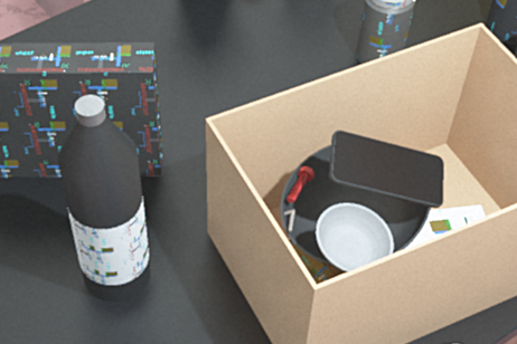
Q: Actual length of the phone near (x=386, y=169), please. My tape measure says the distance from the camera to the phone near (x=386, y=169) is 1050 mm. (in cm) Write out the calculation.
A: Depth ≈ 105.0 cm, as given
Opposite edges: (330, 155), (443, 183)
Size in the image = √((443 - 330)² + (183 - 155)²) = 116 px
Focal length ≈ 910 px
Physical size = depth × size in the image / focal length = 105.0 × 116 / 910 = 13.4 cm
